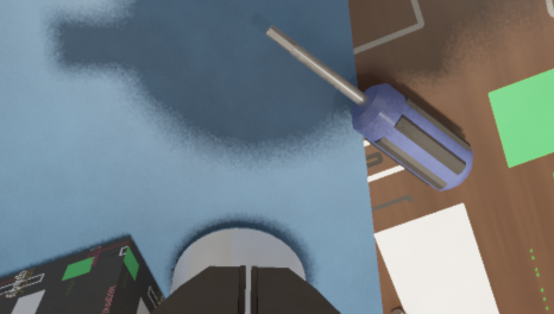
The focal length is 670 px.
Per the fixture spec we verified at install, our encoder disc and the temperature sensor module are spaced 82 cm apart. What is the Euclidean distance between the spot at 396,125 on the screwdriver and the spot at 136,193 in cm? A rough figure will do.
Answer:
10 cm
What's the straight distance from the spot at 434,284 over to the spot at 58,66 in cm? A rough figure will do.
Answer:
17 cm
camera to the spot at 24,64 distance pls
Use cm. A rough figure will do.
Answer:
23 cm
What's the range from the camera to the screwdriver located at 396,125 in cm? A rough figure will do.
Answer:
22 cm
